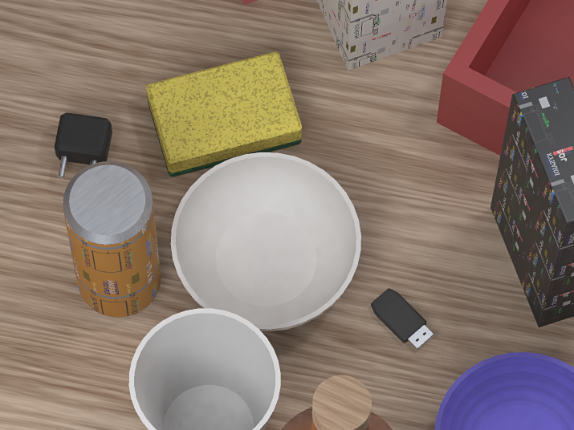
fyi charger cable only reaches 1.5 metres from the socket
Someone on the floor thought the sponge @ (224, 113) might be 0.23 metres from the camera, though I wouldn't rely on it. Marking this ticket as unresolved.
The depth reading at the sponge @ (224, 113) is 1.74 metres.
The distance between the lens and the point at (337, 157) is 1.75 metres.
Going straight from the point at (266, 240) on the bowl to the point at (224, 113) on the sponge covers 0.09 metres.
